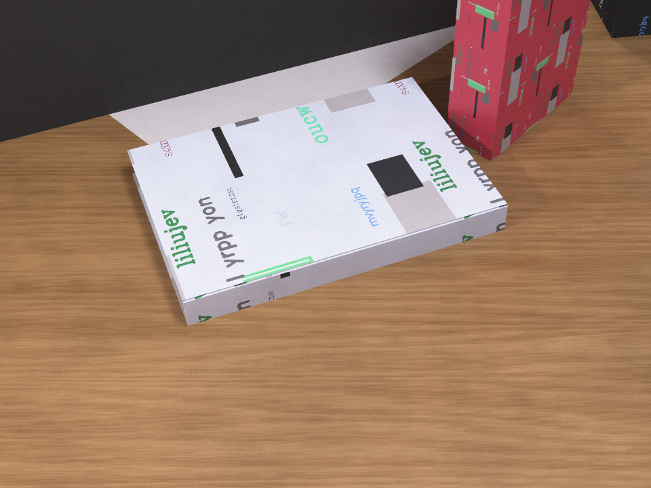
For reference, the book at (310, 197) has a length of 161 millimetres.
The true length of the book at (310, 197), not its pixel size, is 161 millimetres.
